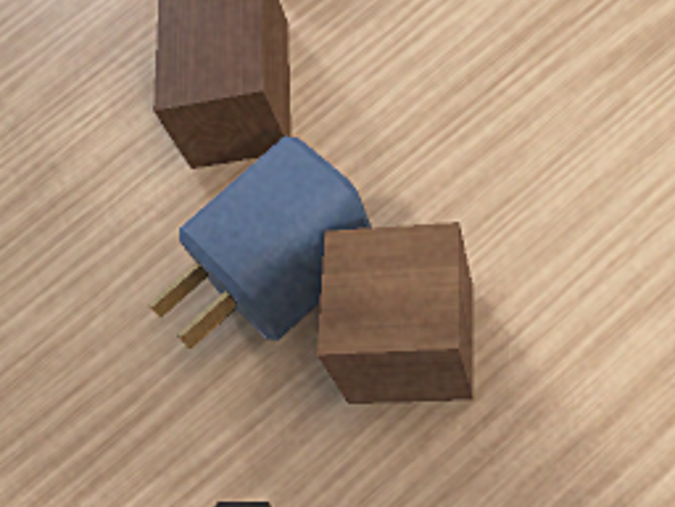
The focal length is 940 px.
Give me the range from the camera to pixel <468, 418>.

Close to 23.7 centimetres.

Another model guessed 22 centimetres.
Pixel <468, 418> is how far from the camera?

Estimated at 23.7 centimetres.

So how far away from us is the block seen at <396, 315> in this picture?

Close to 21.9 centimetres.

